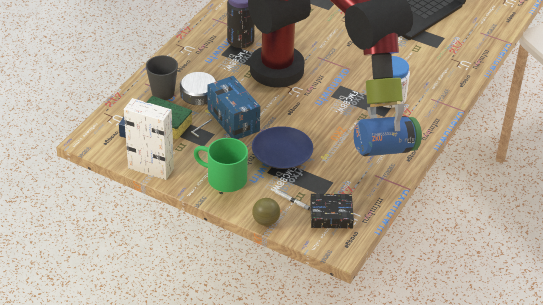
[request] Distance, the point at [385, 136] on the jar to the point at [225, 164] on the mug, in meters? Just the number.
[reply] 0.33
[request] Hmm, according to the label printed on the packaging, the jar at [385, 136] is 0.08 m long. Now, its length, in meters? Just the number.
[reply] 0.08
